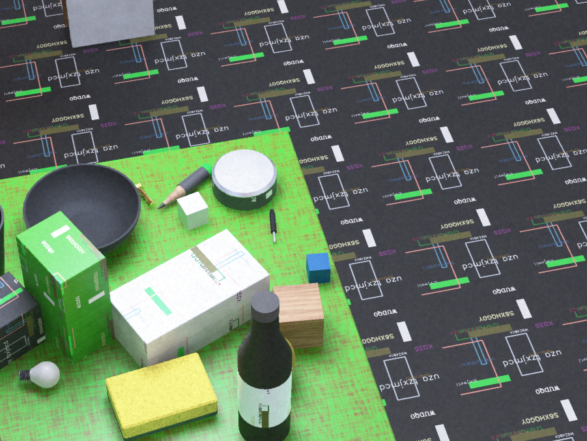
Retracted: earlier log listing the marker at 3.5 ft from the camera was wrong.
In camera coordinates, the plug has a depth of 6.5 ft.
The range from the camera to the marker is 6.6 ft.
